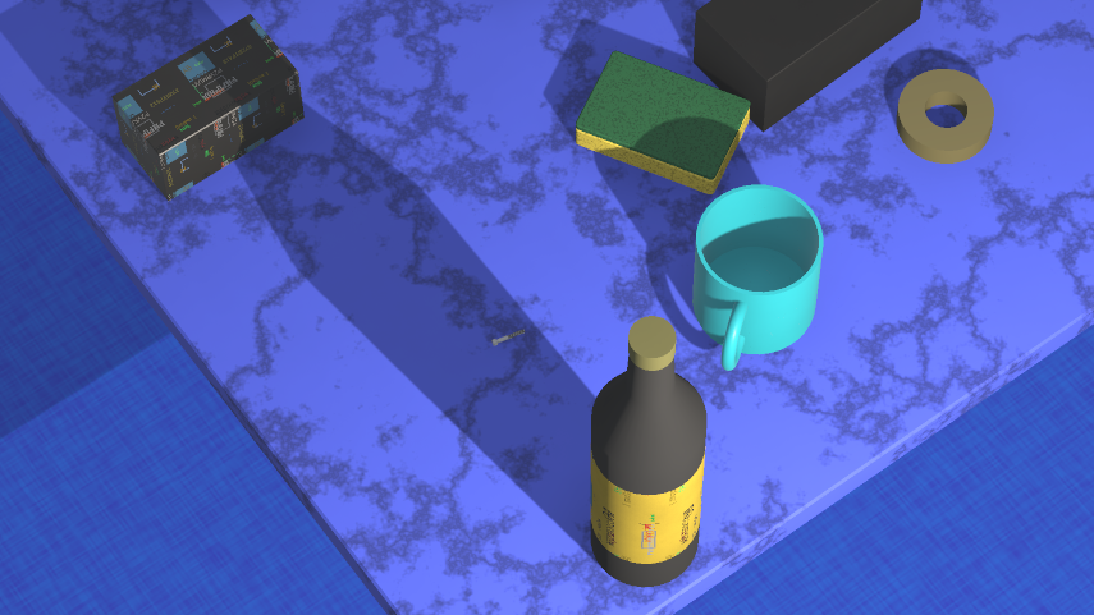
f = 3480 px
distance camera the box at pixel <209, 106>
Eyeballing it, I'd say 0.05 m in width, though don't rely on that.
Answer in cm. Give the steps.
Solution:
Real span ≈ 8.9 cm
Opposite edges: (179, 56), (240, 157)
Span in pixels = √((240 − 179)² + (157 − 56)²) = 118 px
Distance from the camera = focal length × real span / span in pixels = 3480 × 8.9 / 118 = 262.5 cm
